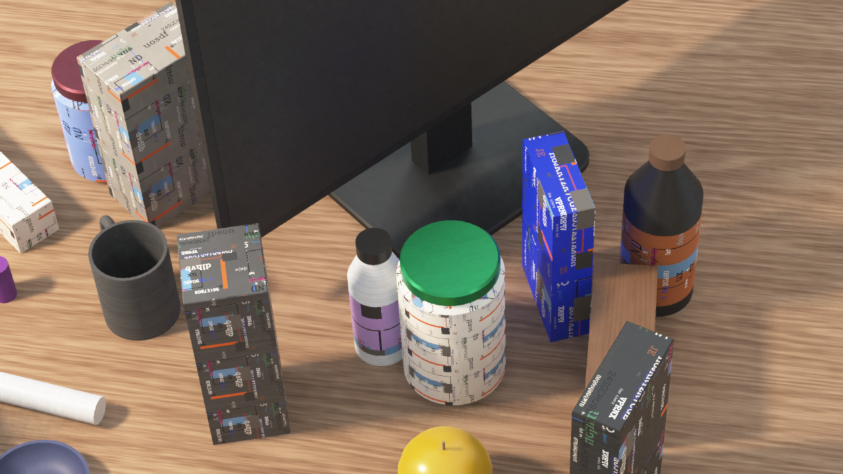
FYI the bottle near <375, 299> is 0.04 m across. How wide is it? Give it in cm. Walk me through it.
Physical size ≈ 4.0 cm (your figure)
No estimate is needed, so the answer is 4.0 cm.
